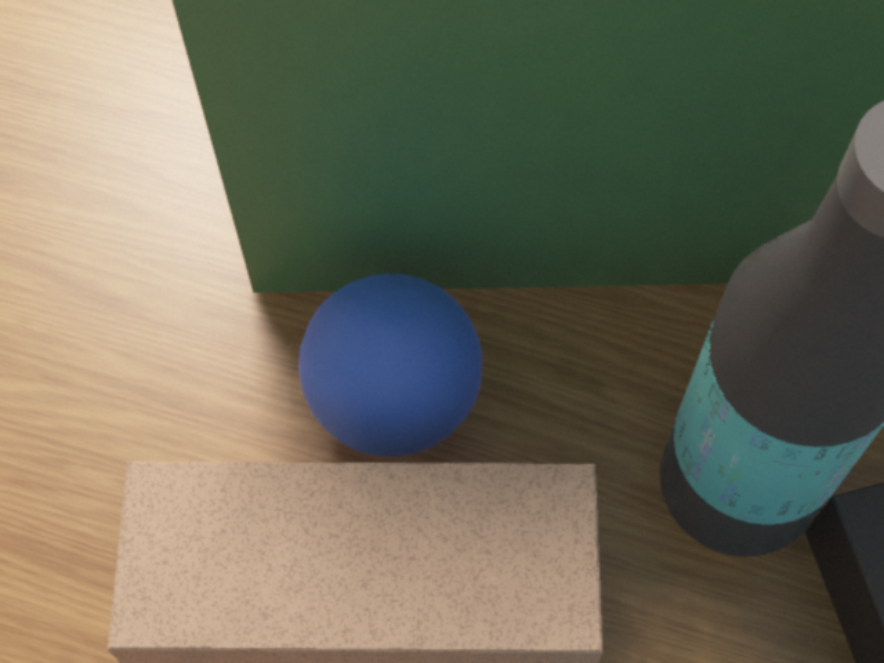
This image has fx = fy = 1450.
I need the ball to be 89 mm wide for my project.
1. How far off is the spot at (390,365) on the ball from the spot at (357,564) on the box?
71 mm.
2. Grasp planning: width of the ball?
64 mm.
